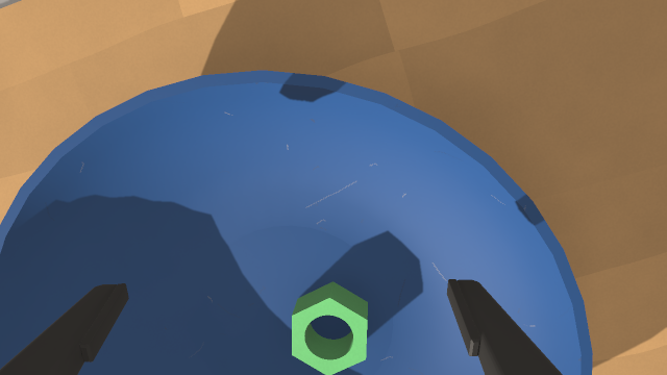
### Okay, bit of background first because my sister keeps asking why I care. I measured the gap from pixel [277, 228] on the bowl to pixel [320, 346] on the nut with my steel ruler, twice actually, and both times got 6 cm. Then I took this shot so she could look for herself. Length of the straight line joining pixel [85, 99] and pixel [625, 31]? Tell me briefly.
Straight line: 24 cm.

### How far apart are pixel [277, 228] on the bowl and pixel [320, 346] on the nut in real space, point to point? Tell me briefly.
Using the given value, 6 cm.

